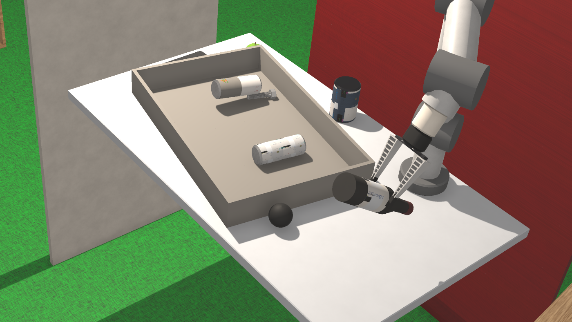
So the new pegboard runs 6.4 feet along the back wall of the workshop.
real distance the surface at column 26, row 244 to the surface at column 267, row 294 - 2.9 feet
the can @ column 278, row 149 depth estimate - 6.9 feet
